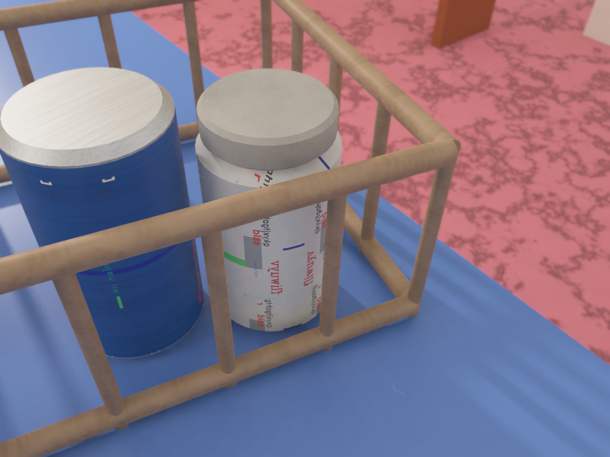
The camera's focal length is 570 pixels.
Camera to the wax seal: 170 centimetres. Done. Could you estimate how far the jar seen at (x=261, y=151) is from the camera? 21.2 centimetres.
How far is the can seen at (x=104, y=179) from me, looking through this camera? 20.1 centimetres.
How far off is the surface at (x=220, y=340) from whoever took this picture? 24.2 centimetres.
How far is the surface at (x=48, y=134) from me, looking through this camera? 20 centimetres.
